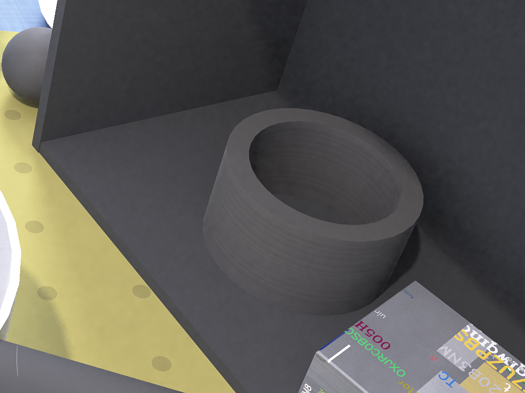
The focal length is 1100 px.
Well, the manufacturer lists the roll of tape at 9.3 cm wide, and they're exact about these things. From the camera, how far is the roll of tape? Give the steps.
True size = 9.3 cm (your figure)
Edges: (215, 182), (406, 242)
Size in pixels = sqrt((406 - 215)^2 + (242 - 182)^2) = 200 px
Depth = focal length * true size / size in pixels = 1100 * 9.3 / 200 = 51.1 cm
